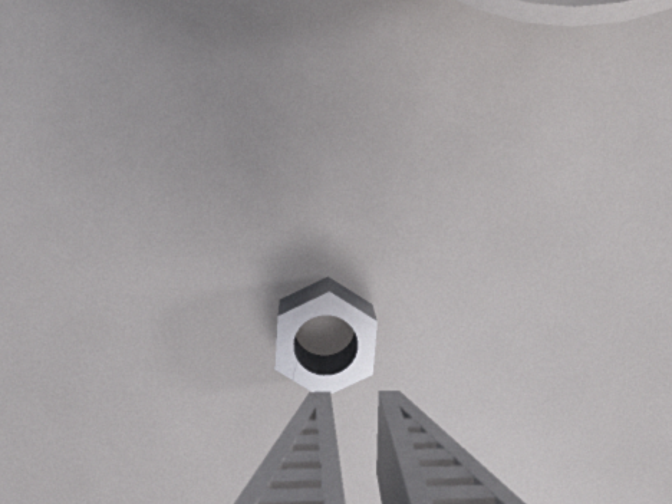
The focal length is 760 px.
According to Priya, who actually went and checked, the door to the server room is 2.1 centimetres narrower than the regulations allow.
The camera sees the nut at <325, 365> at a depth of 15.5 centimetres.
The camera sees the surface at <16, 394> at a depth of 16 centimetres.
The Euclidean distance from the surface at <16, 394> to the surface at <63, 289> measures 2.6 centimetres.
